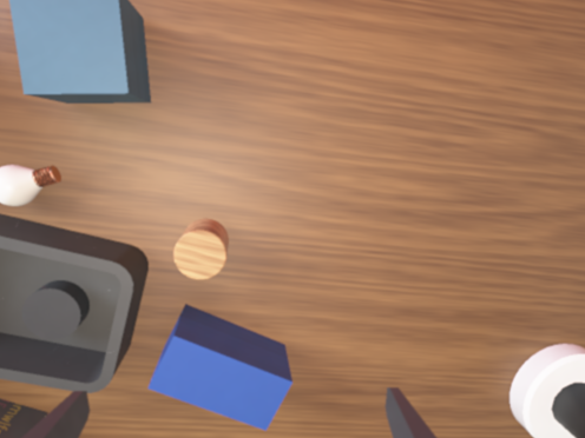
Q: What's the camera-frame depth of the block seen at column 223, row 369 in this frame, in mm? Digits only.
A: 252
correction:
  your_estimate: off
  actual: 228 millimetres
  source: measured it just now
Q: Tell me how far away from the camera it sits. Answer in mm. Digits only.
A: 228
